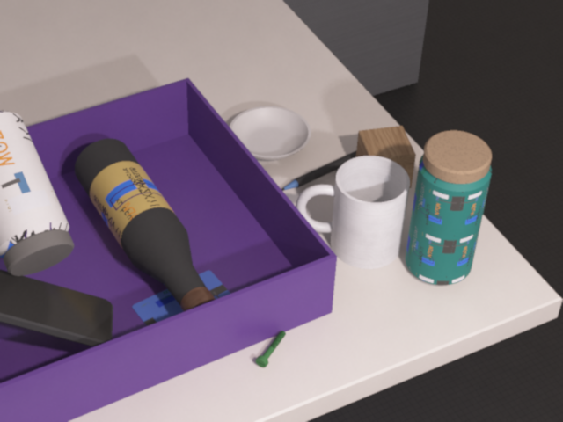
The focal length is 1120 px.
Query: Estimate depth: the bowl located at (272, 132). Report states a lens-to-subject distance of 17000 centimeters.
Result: 17000 centimeters can't be right. It looks like about 123.8 centimeters.
